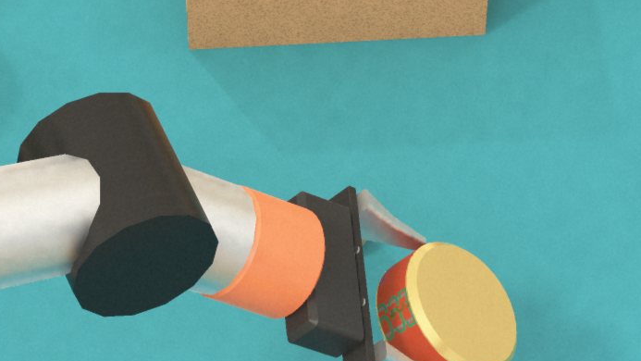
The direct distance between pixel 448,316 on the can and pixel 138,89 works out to 1.2ft.
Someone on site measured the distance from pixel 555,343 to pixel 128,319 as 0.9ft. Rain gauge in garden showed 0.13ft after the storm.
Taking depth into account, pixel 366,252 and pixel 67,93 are 0.8ft apart.
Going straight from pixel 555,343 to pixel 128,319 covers 0.9ft.
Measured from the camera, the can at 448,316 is 5.9ft away.
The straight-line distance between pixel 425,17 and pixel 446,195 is 0.5ft.
